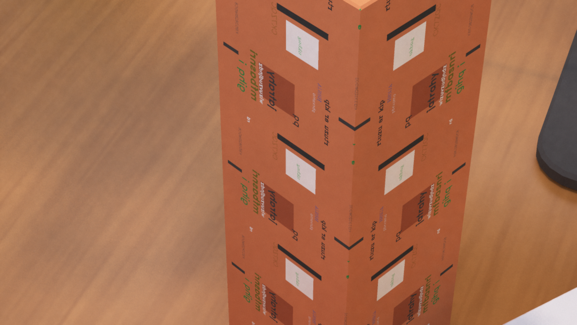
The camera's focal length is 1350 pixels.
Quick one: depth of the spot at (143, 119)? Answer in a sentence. I'd estimate 706 mm.
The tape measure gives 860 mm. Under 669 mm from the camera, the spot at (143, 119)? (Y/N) N
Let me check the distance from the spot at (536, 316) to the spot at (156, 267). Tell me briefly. 222 mm
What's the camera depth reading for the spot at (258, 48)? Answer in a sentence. That's 572 mm.
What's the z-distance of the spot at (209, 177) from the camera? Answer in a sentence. The depth is 821 mm.
